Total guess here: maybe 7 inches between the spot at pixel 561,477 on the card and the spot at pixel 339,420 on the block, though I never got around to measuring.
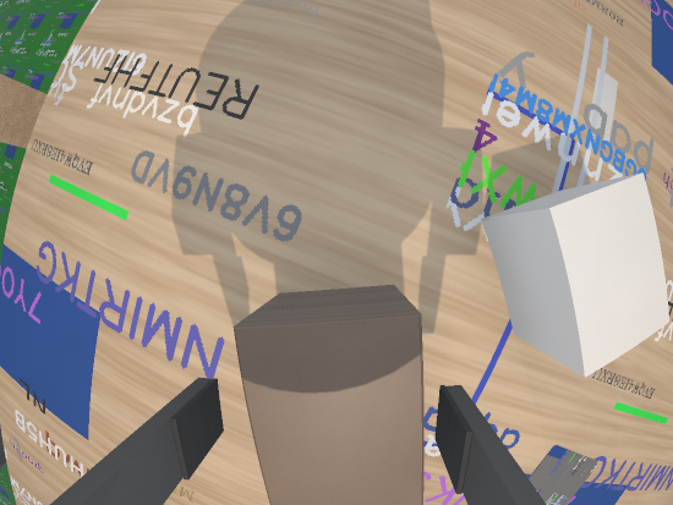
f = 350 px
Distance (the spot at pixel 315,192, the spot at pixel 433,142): 2.5 inches
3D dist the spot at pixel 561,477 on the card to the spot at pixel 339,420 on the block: 7.3 inches
